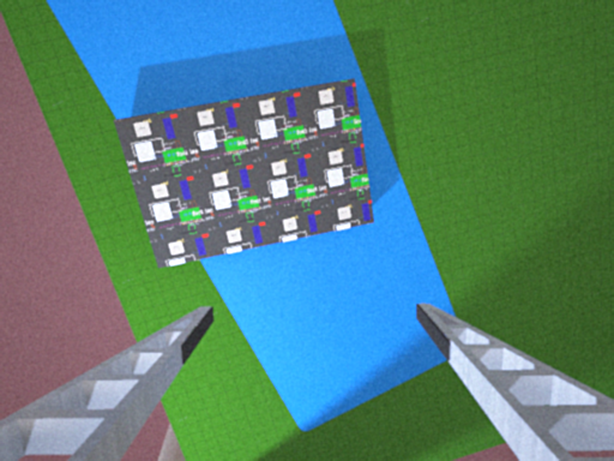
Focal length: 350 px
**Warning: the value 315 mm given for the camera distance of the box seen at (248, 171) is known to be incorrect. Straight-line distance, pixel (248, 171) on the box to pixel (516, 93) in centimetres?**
From pixel (248, 171) on the box to pixel (516, 93) it is 31.6 cm.

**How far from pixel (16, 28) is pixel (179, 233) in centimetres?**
Between pixel (179, 233) and pixel (16, 28), the distance is 23.7 cm.

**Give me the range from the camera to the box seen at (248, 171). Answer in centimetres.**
Relative to the camera, the box seen at (248, 171) sits at a depth of 33.4 cm.

